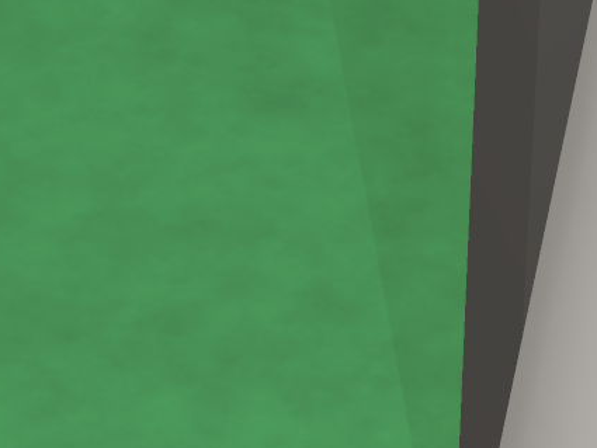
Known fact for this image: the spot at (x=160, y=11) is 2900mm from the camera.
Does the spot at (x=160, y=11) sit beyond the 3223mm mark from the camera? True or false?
false
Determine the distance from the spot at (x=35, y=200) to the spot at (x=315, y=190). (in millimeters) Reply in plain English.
The direct distance between the spot at (x=35, y=200) and the spot at (x=315, y=190) works out to 161mm.
